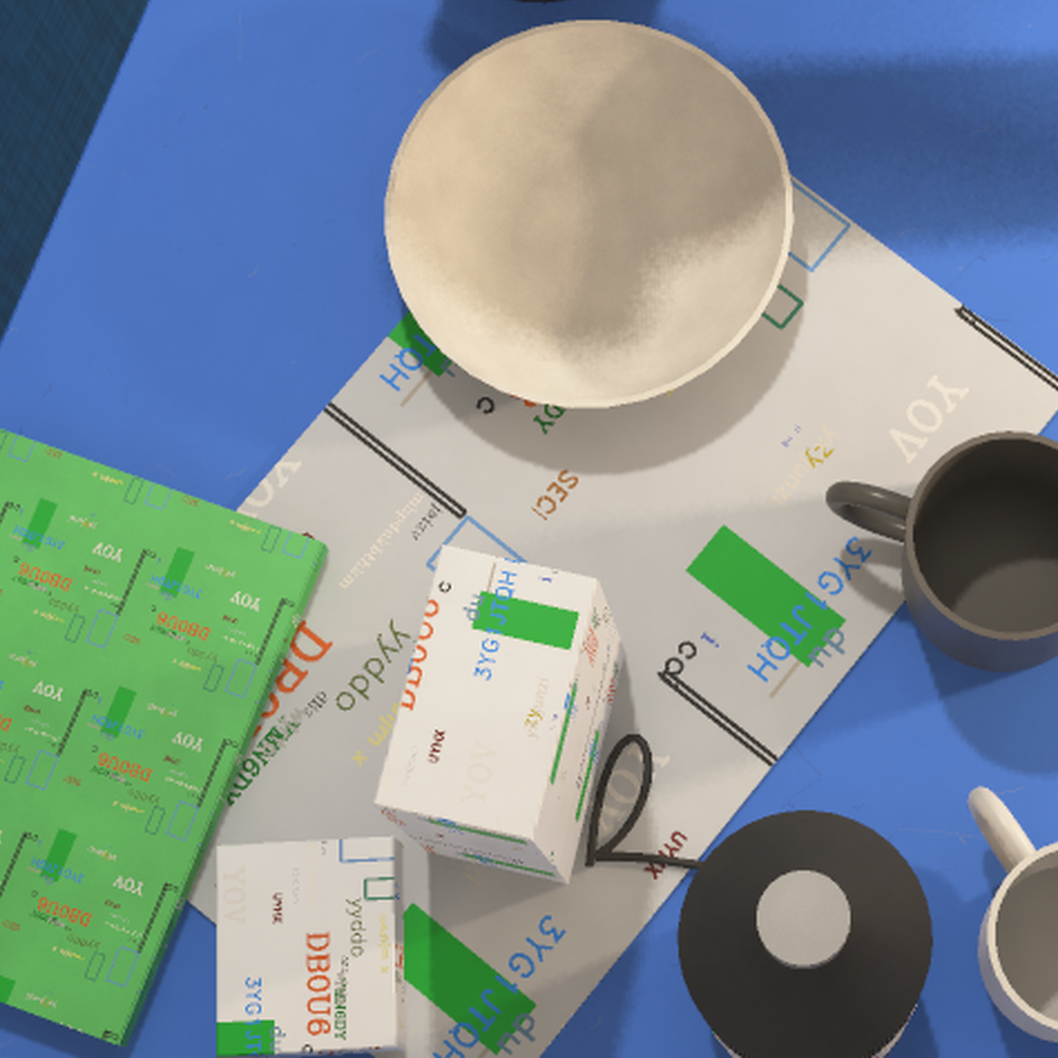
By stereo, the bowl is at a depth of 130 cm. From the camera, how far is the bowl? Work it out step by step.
Depth ≈ 130.0 cm (as stated)
There's nothing to calculate: the depth is 130.0 cm.
